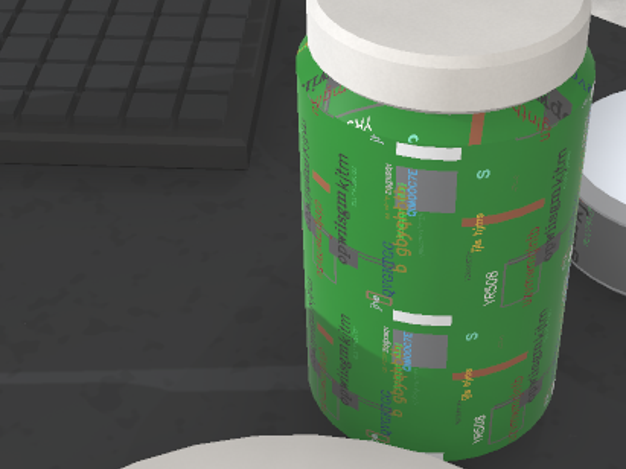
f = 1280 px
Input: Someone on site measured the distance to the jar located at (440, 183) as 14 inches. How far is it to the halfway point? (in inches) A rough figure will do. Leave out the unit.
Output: 7
